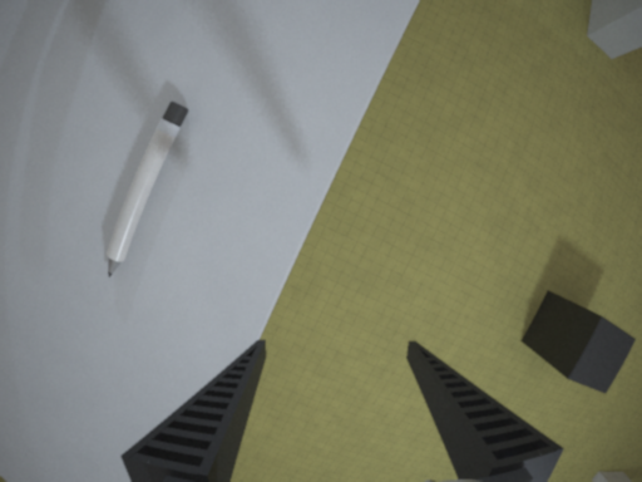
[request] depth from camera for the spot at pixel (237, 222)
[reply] Around 9.3 inches.
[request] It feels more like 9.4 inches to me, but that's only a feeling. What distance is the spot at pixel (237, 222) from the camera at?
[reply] It's 9.3 inches away.
